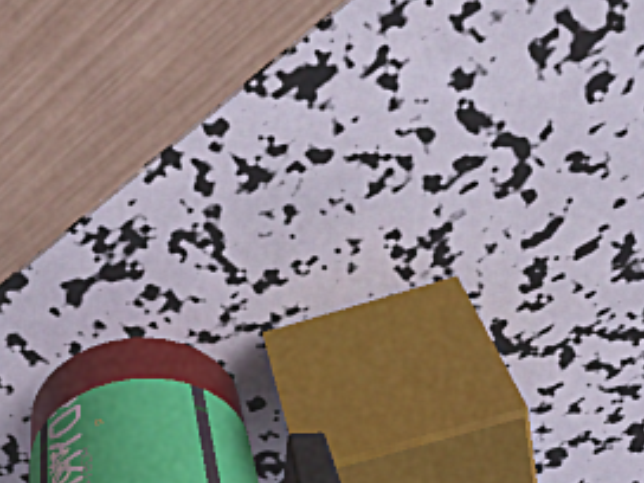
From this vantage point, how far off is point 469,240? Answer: 256 mm.
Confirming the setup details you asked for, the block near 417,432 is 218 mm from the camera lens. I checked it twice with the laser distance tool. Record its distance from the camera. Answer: 218 mm.
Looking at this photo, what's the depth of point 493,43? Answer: 223 mm.
